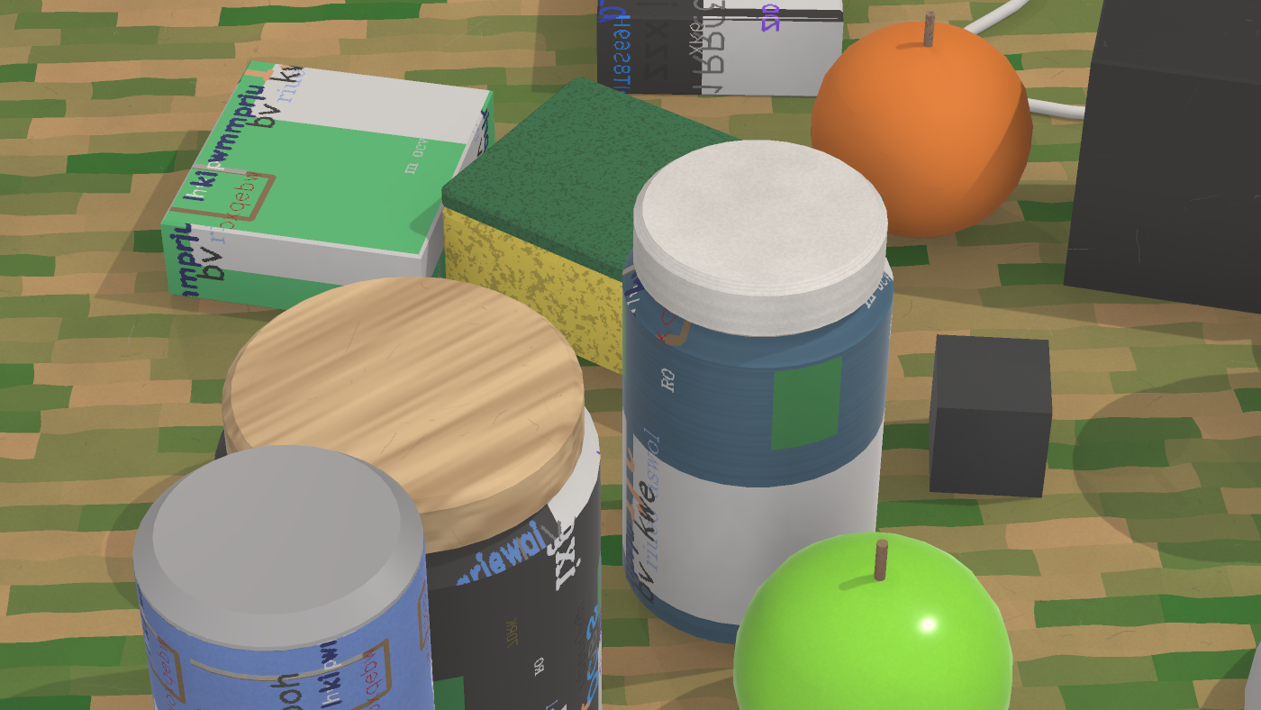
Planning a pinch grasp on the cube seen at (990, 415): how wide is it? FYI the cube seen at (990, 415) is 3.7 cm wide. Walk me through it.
Actual size = 3.7 cm (your figure)
No estimate is needed, so the answer is 3.7 cm.
